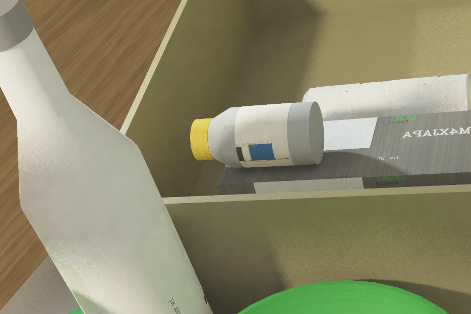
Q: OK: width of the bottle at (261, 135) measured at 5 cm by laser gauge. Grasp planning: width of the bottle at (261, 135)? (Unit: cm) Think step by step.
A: Actual size ≈ 5.0 cm (given)
There's nothing to calculate: the width is 5.0 cm.
